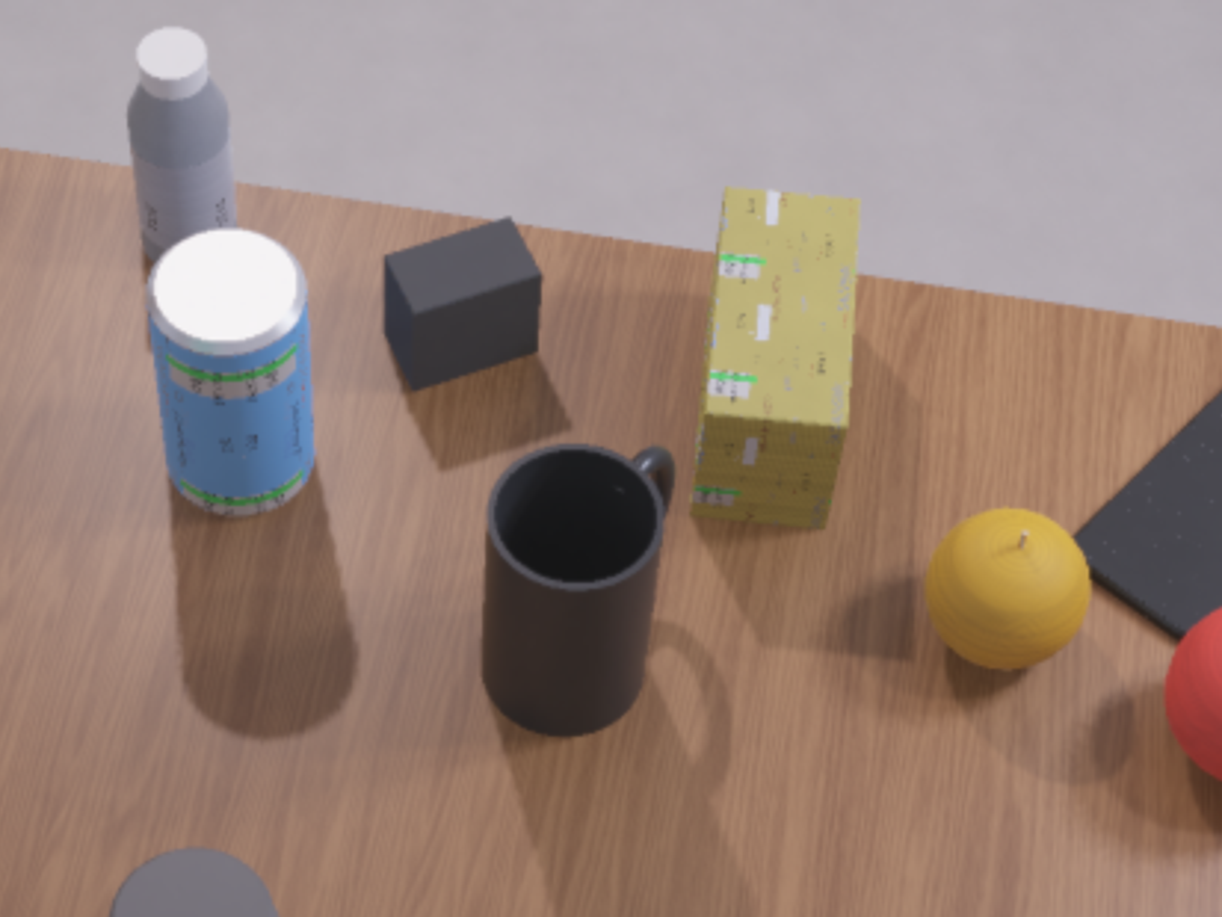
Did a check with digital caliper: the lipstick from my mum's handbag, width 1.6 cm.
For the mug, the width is 7 cm.
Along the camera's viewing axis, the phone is 125 cm out.
